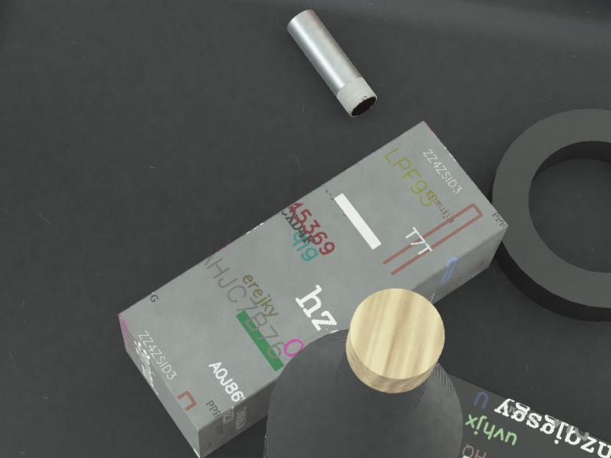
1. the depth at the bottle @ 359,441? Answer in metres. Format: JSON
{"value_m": 0.525}
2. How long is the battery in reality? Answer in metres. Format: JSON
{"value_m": 0.067}
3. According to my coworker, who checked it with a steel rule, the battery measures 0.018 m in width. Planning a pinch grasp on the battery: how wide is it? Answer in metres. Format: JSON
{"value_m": 0.018}
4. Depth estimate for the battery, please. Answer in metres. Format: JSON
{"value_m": 0.811}
